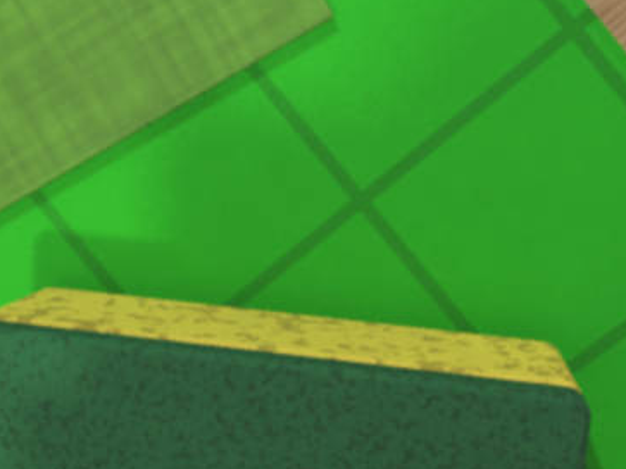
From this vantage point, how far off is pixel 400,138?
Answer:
6.2 inches
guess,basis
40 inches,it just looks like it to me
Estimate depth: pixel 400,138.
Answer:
6.2 inches
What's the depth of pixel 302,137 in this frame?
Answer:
6.2 inches
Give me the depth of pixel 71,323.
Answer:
5.5 inches
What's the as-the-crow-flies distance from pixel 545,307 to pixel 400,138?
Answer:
1.4 inches
